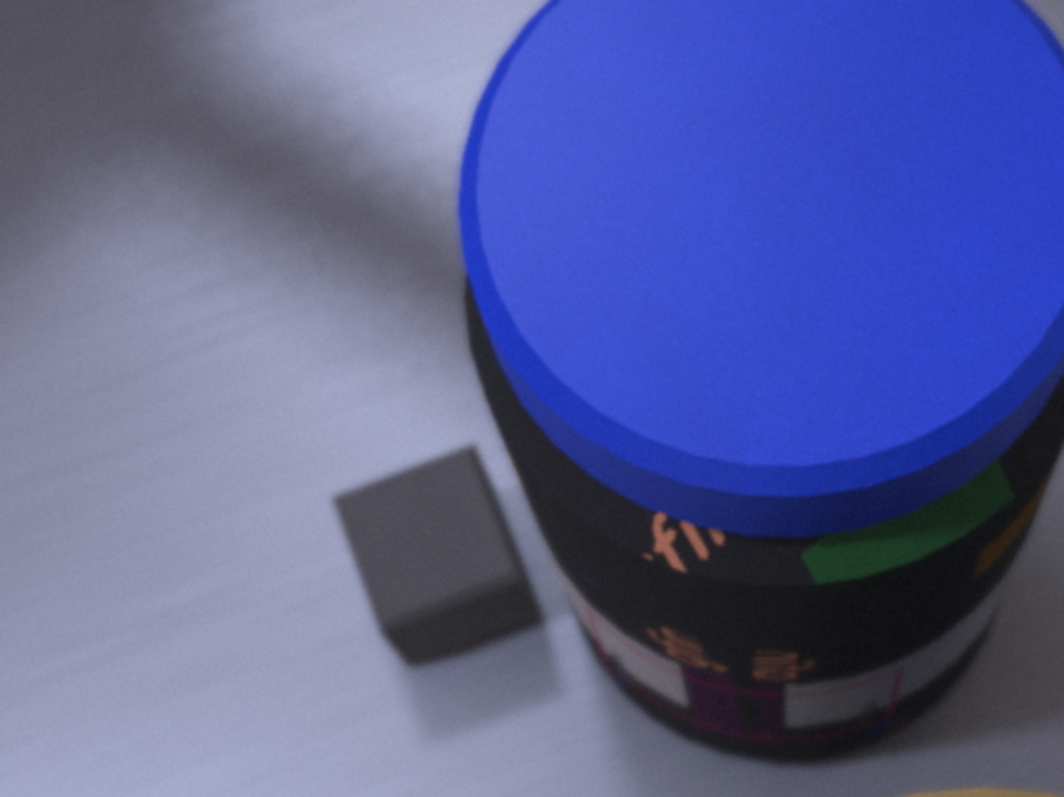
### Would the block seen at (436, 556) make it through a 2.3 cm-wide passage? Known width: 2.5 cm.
no

